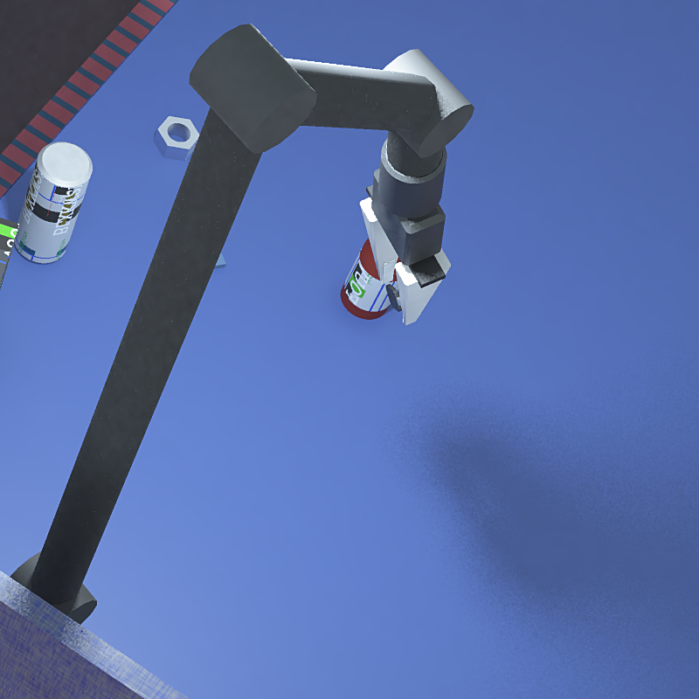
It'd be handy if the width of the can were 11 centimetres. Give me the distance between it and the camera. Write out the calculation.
Real size ~ 5.3 cm
Endpoints: (26, 193), (79, 211)
Apparent size = sqrt((79 - 26)**2 + (211 - 193)**2) = 56 px
Focal length ~ 2490 px
Depth = focal length * real size / apparent size = 2490 * 5.3 / 56 = 235.7 cm
